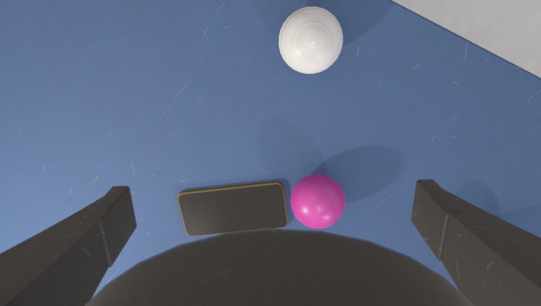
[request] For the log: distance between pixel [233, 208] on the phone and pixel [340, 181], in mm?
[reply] 147 millimeters.
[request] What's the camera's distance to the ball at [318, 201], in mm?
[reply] 394 millimeters.
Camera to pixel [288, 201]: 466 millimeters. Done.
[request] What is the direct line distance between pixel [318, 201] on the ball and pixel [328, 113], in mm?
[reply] 108 millimeters.
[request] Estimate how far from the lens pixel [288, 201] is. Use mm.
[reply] 466 millimeters.
